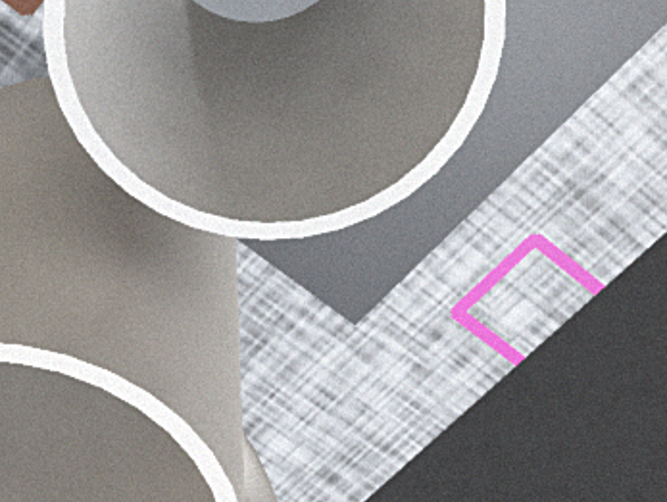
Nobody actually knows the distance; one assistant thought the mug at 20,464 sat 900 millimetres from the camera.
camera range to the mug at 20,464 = 244 millimetres
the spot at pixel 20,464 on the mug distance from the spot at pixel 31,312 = 92 millimetres
